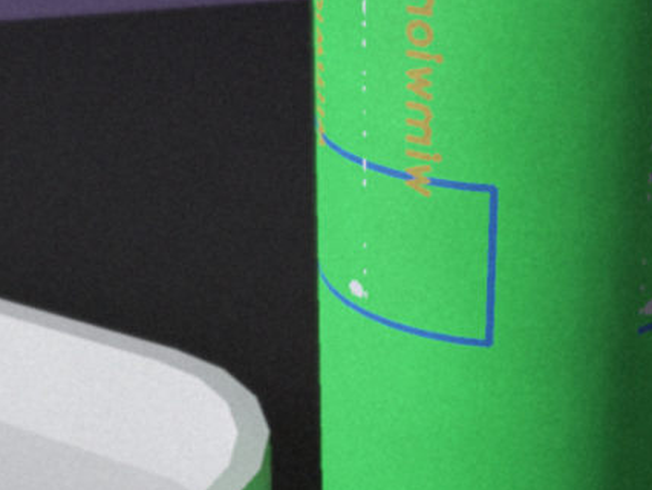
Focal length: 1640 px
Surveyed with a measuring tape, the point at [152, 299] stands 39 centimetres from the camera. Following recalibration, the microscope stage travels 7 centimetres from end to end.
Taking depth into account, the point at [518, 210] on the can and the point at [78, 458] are 14 centimetres apart.
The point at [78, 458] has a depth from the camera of 32 centimetres.
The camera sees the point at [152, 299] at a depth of 39 centimetres.
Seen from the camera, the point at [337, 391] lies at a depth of 24 centimetres.
